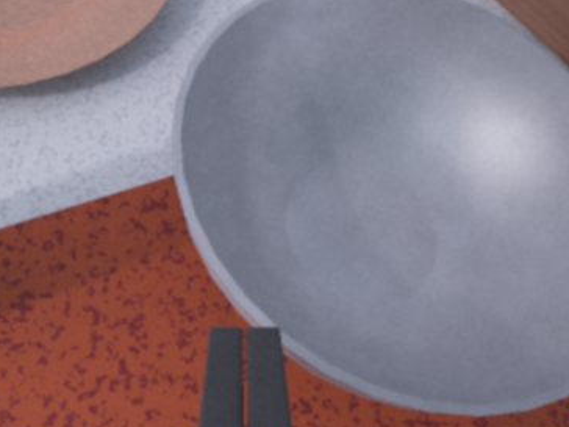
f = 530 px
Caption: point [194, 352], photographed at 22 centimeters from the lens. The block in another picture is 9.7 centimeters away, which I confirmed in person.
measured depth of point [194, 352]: 22 centimeters
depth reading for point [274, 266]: 24 centimeters
